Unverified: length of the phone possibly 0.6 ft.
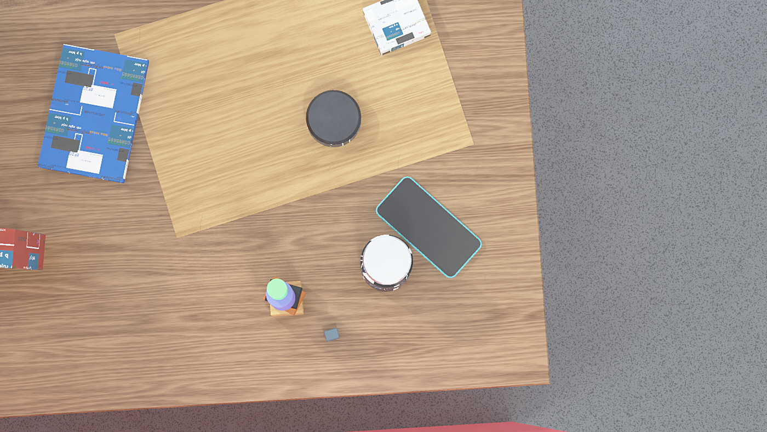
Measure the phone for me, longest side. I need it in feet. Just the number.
0.5
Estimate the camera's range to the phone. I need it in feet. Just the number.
8.2
